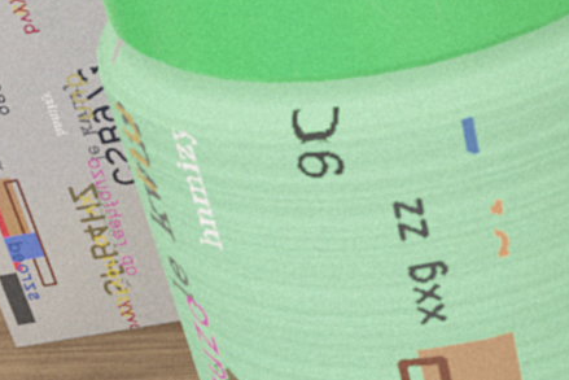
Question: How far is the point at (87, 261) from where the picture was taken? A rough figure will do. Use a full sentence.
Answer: The point at (87, 261) is at a depth of 32cm.

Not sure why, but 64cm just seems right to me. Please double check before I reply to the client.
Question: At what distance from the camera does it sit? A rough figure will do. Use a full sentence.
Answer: Seen from the camera, the point at (87, 261) lies at a depth of 32cm.

